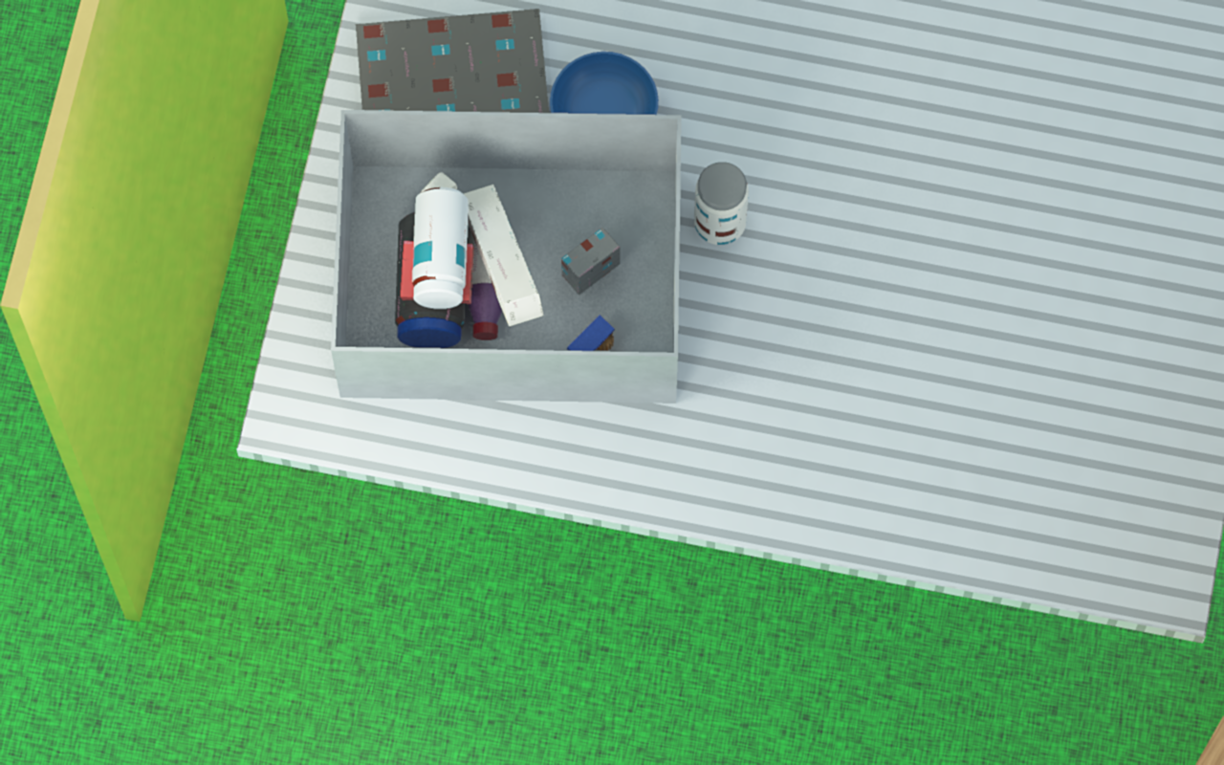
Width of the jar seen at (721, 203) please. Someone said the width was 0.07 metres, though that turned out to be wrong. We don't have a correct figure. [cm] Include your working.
Depth ~ 510.5 cm
Opposite edges: (695, 201), (747, 204)
Size in the image = sqrt((747 - 695)**2 + (204 - 201)**2) = 52 px
Focal length ~ 4320 px
True size = depth * size in the image / focal length = 510.5 * 52 / 4320 = 6.1 cm
